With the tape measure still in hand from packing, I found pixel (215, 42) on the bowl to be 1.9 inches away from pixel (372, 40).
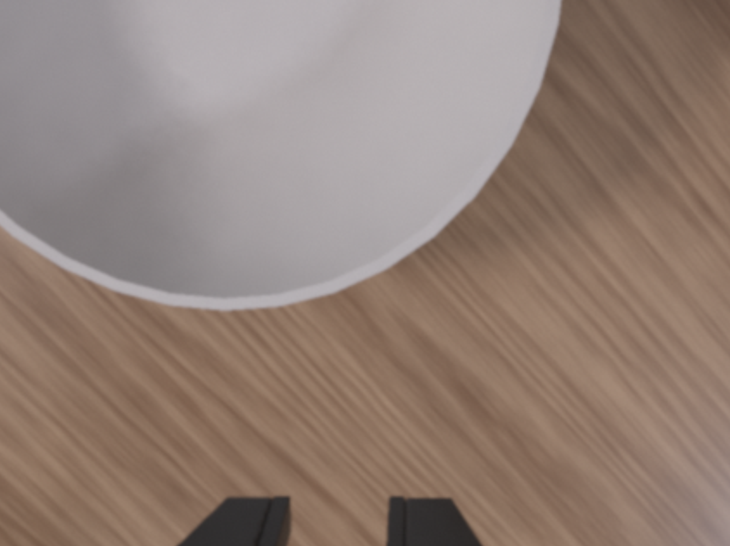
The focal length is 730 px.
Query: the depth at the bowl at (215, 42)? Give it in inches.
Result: Approx. 8.8 inches.
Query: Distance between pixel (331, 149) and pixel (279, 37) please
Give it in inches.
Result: Approx. 1.5 inches.
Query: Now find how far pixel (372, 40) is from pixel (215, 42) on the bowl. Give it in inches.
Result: 1.9 inches.
